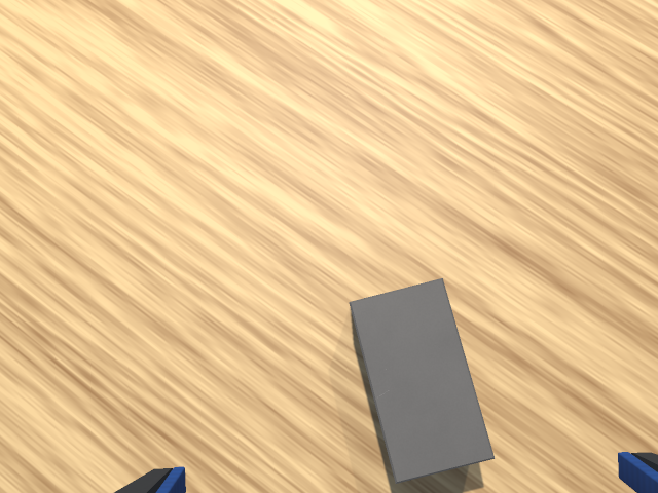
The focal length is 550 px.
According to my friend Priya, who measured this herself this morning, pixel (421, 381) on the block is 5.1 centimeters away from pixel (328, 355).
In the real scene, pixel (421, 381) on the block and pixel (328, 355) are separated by 5.1 centimeters, point to point.
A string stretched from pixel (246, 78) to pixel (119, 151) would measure 6.9 centimeters.
